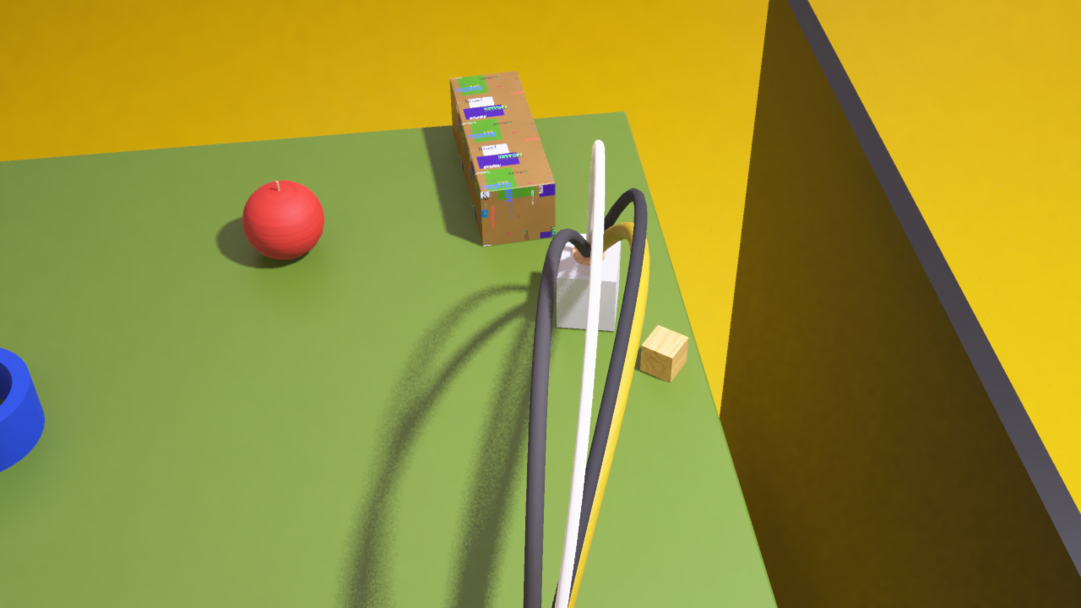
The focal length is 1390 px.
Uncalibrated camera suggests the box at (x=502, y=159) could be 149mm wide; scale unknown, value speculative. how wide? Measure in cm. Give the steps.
Depth ~ 130.4 cm
Edges: (463, 167), (542, 147)
Size in the image = sqrt((542 - 463)**2 + (167 - 147)**2) = 81 px
True size = depth * size in the image / focal length = 130.4 * 81 / 1390 = 7.6 cm
